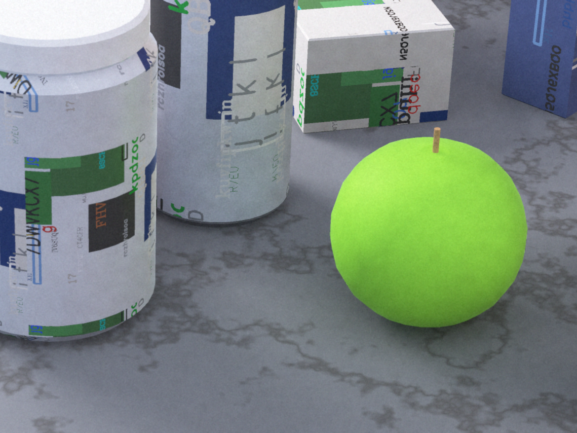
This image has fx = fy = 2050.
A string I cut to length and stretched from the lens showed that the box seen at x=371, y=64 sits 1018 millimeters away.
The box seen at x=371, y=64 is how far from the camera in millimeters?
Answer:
1018 millimeters
